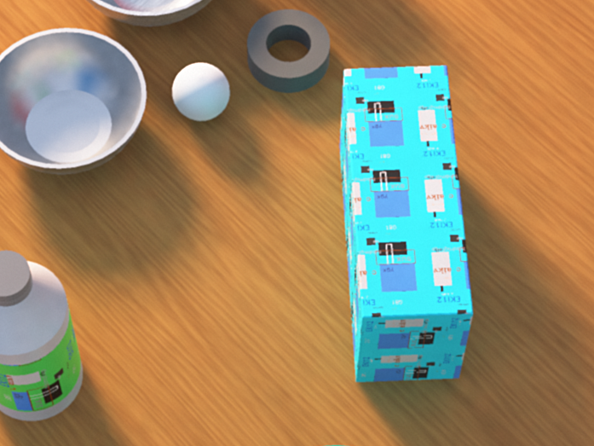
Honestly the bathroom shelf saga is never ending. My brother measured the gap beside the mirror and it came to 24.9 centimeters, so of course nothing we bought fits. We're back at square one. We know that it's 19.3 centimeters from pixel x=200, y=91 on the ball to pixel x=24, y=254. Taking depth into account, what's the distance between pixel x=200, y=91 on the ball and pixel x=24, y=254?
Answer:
It's 19.3 centimeters, as stated.
